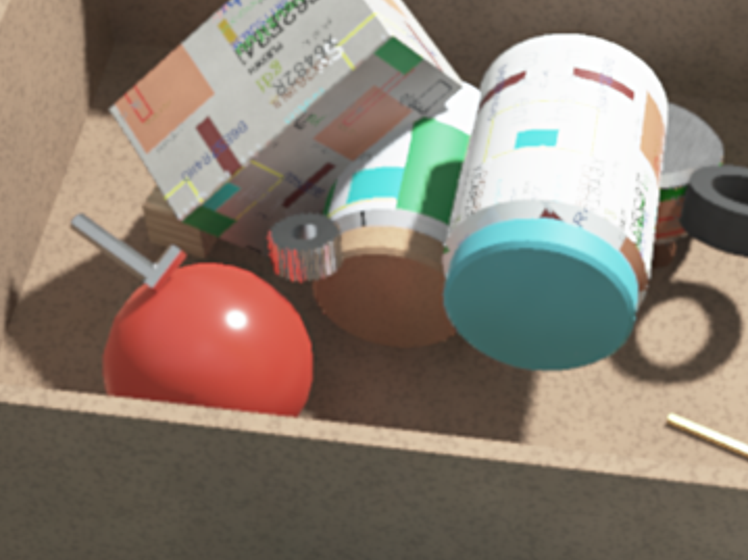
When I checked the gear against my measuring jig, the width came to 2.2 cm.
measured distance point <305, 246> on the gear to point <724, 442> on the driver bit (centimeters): 15
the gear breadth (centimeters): 2.2
